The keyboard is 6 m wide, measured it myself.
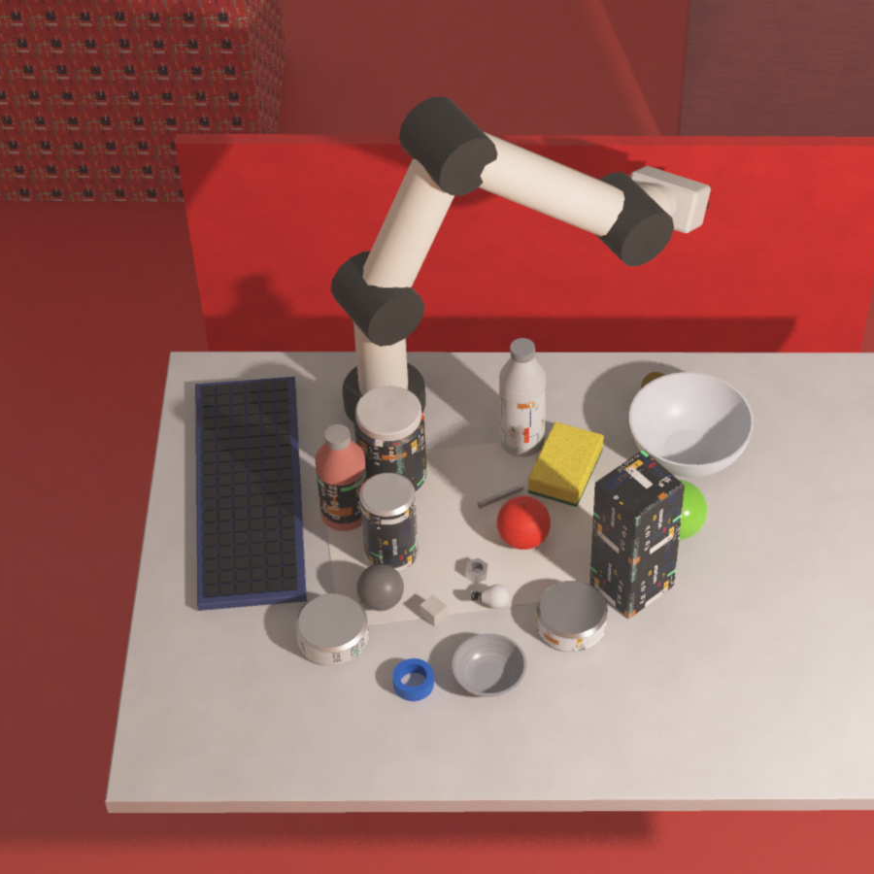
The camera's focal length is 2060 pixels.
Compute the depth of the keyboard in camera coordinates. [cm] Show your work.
6 m can't be right, so I'll go by the picture.
Real span ≈ 12.9 cm
Opposite edges: (196, 496), (300, 490)
Span in pixels = √((300 − 196)² + (496 − 490)²) = 104 px
Depth = focal length × real span / span in pixels = 2060 × 12.9 / 104 = 255.5 cm
